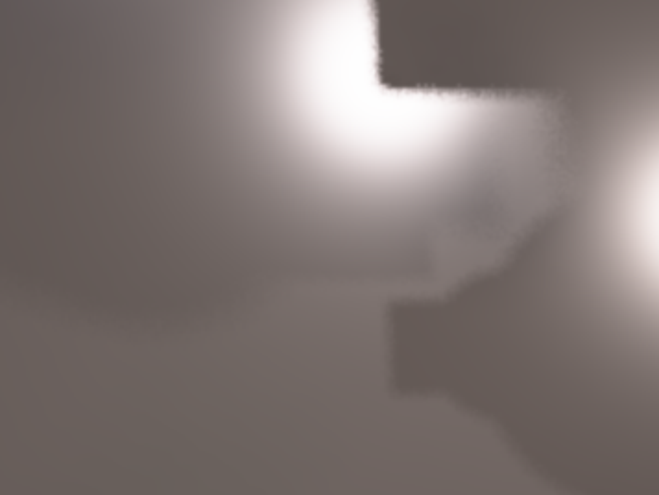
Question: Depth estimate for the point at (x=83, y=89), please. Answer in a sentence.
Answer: The depth is 6.7 inches.

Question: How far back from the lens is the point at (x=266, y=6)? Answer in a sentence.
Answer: The depth is 6.4 inches.

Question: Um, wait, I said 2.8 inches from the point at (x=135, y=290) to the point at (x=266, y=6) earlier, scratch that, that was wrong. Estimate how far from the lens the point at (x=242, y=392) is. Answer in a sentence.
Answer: It's about 7.2 inches away.

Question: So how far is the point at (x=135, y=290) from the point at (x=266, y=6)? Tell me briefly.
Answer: Straight line: 2.6 inches.

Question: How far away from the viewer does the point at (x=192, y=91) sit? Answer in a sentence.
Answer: It's about 6.6 inches away.

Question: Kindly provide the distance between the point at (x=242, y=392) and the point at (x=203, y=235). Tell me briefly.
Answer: Approximately 1.4 inches.

